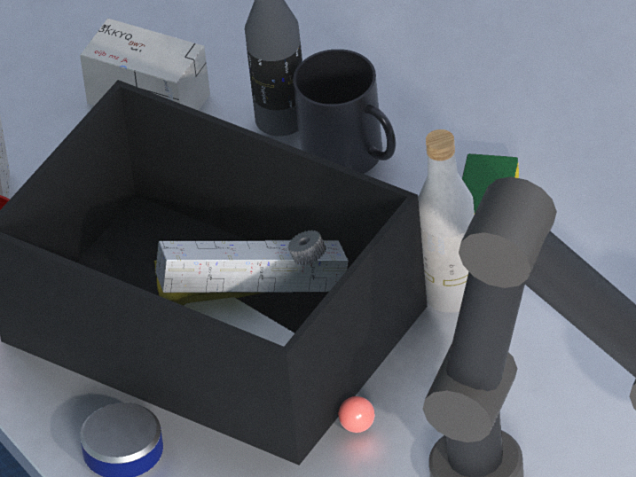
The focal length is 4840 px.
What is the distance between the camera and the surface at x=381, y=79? 17.9 ft
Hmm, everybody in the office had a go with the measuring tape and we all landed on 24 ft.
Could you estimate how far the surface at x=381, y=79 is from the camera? 24 ft
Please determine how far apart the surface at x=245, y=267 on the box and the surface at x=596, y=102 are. 2.3 ft
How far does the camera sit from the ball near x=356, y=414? 22.2 ft
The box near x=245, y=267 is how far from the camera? 22.5 ft
